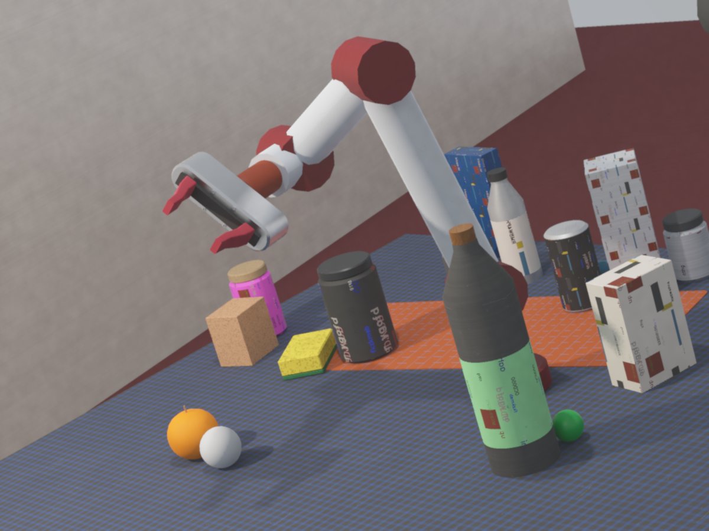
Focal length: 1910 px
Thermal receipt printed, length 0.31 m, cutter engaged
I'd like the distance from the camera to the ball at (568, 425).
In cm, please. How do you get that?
Physical size ≈ 3.6 cm
Edges: (554, 429), (582, 421)
Size in the image = √((582 - 554)² + (429 - 421)²) = 29 px
Depth = focal length · physical size / size in the image = 1910 · 3.6 / 29 = 237.1 cm
